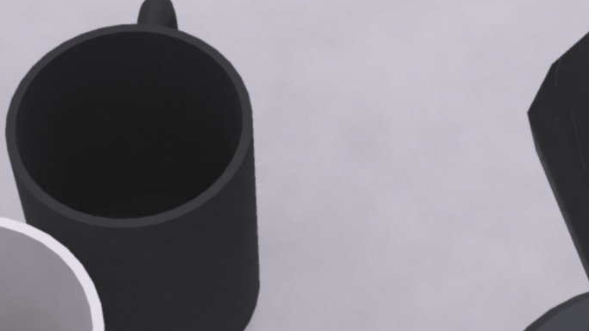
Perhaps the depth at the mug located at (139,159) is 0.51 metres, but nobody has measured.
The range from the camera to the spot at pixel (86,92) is 0.56 metres.
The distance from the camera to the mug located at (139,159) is 0.6 metres.
